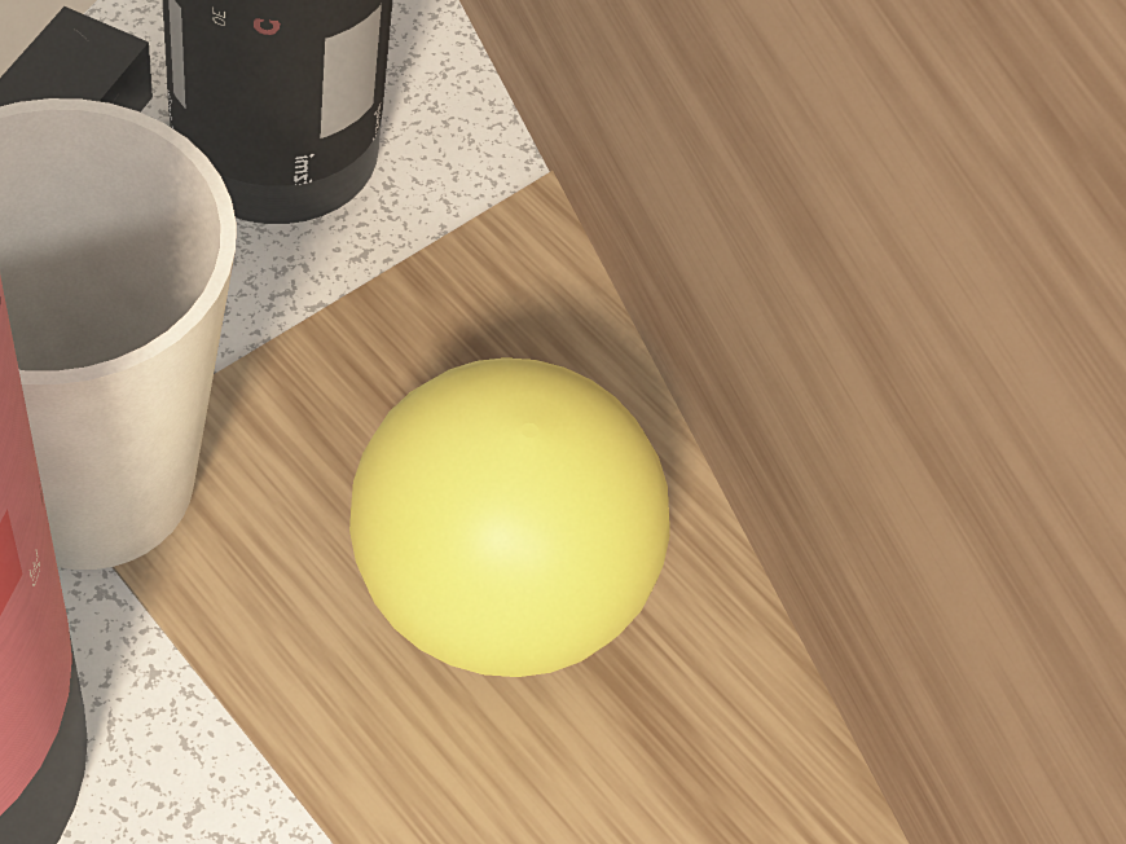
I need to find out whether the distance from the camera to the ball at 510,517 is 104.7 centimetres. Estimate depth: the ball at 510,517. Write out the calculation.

Real size ≈ 6.3 cm
Endpoints: (373, 598), (646, 438)
Size in the image = sqrt((646 - 373)^2 + (598 - 438)^2) = 316 px
Focal length ≈ 1750 px
Depth = focal length * real size / size in the image = 1750 * 6.3 / 316 = 34.9 cm
